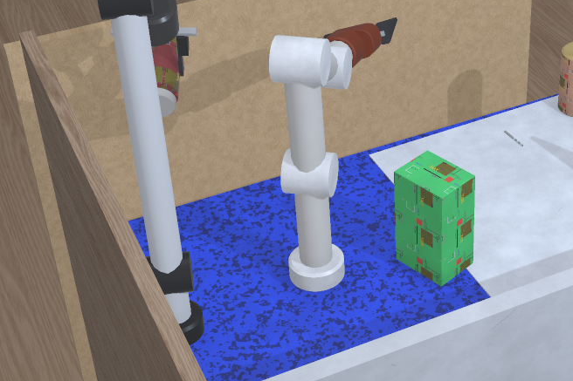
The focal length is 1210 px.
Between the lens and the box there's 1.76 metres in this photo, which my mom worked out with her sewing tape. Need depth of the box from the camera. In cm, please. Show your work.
Distance from the camera ≈ 176.0 cm (from the question)
So the depth is 176.0 cm.
